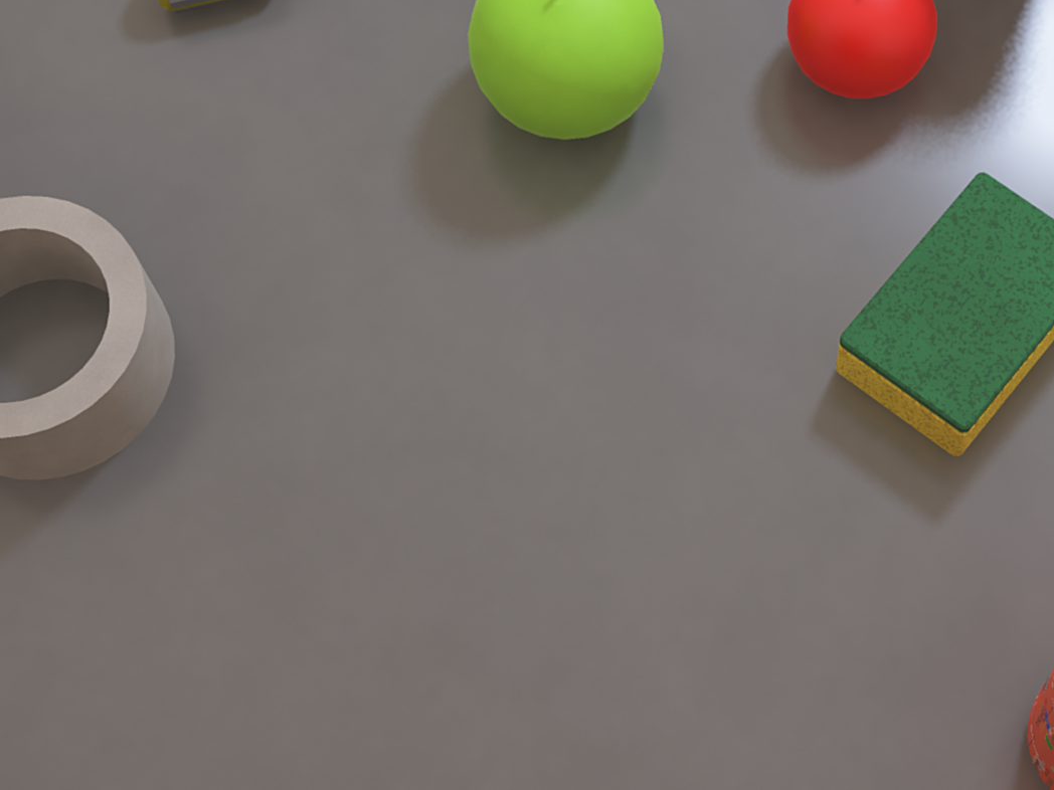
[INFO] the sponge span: 10 centimeters
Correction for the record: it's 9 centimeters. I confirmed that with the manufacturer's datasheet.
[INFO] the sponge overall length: 9 centimeters
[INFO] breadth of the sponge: 6 centimeters
